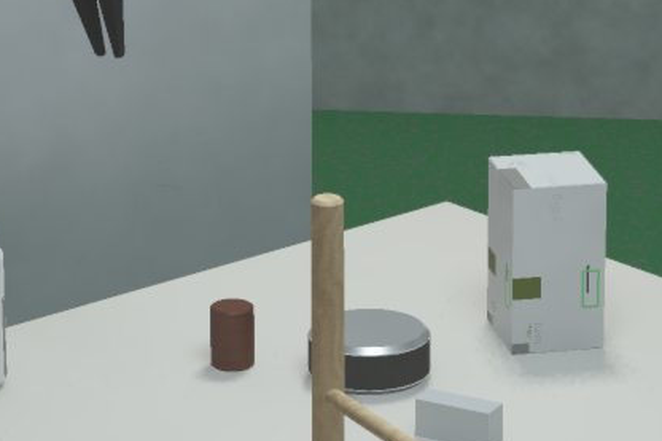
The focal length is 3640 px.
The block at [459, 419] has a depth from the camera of 2.4 m.
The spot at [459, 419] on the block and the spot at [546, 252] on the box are 0.2 m apart.
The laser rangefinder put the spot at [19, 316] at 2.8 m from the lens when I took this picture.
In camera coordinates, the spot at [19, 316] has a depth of 2.8 m.
